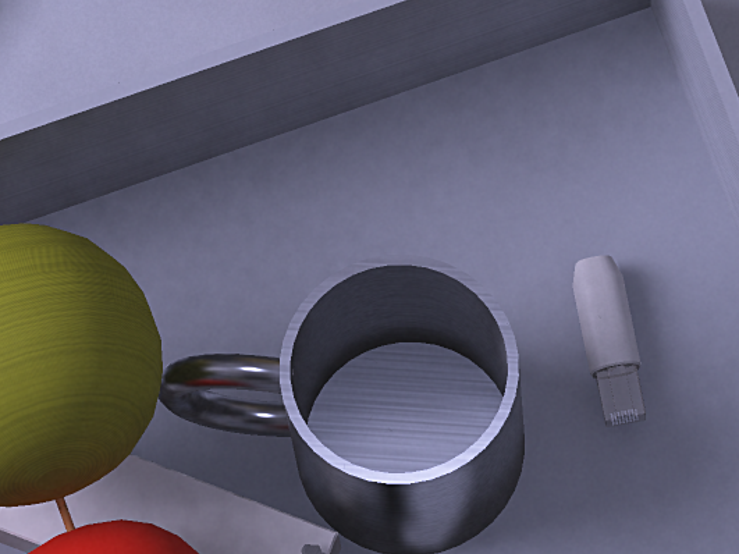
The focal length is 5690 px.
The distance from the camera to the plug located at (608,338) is 1.62 metres.
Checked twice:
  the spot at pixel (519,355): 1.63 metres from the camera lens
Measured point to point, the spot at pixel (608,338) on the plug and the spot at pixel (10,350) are 0.19 metres apart.
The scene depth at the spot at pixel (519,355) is 1.63 metres.
